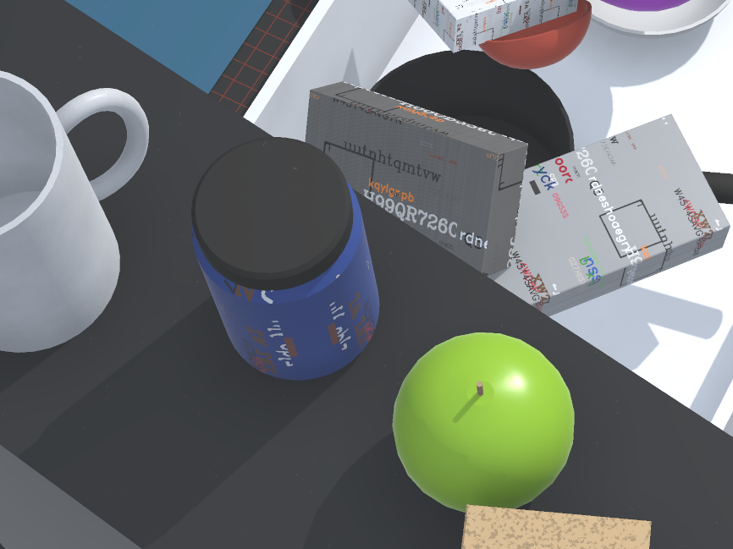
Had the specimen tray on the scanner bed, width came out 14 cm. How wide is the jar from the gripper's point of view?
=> 6.9 cm.
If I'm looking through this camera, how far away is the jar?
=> 79.7 cm.
